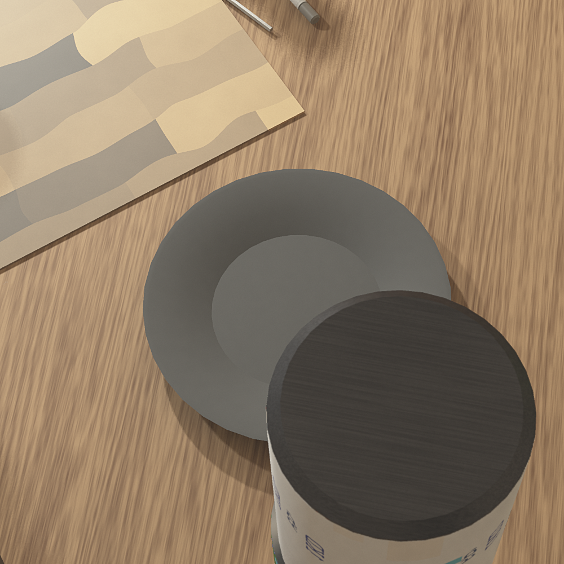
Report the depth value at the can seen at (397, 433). 0.376 m.
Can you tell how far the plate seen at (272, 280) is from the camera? 0.768 m.
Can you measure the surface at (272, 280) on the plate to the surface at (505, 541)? 0.188 m.
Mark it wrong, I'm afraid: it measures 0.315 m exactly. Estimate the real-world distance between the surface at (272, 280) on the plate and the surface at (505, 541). 0.315 m.
